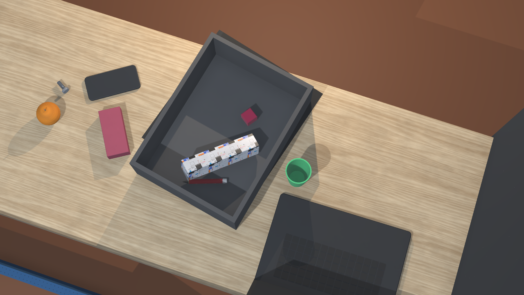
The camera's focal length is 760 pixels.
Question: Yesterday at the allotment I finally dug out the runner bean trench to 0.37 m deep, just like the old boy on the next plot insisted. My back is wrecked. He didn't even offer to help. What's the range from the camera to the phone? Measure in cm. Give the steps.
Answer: Real size ≈ 6.8 cm
Edges: (109, 70), (115, 94)
Apparent size = √((115 − 109)² + (94 − 70)²) = 25 px
Distance from the camera = focal length × real size ÷ apparent size = 760 × 6.8 ÷ 25 = 206.7 cm
